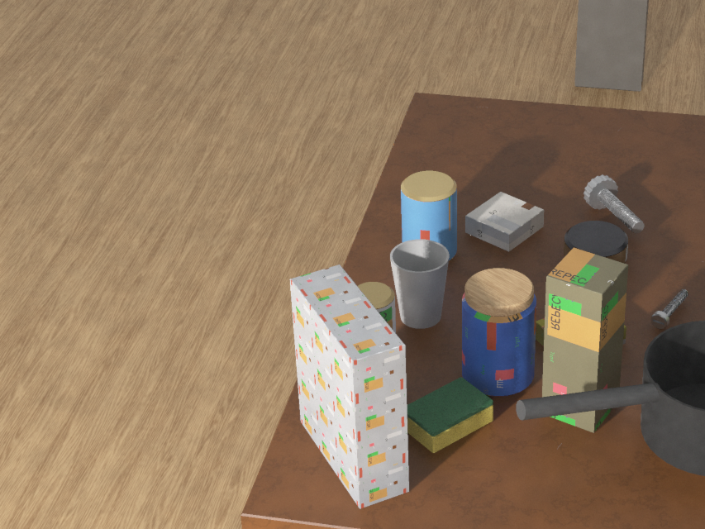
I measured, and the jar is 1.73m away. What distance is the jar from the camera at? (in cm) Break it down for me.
Depth ≈ 173.0 cm (given)
Answer: 173.0 cm
